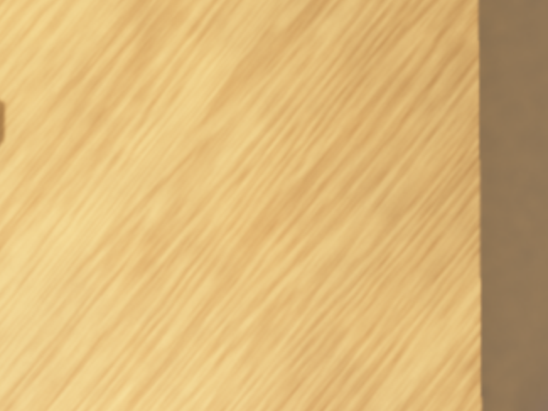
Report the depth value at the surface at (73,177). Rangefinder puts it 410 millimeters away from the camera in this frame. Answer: In camera coordinates, the surface at (73,177) has a depth of 410 millimeters.
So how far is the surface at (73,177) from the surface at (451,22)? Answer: The 3D distance between the surface at (73,177) and the surface at (451,22) comes to 117 millimeters.
